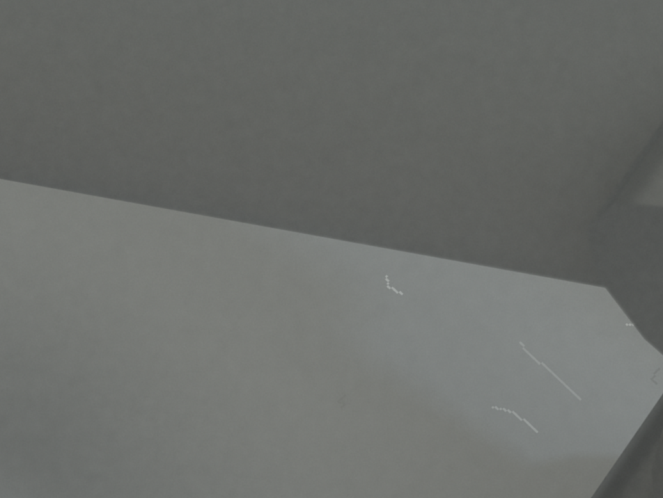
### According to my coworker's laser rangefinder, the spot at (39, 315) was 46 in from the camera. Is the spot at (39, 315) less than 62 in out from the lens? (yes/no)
Yes

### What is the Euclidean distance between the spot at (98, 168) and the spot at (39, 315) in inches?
15.4 in

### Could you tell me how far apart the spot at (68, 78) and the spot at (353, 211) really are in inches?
4.4 in

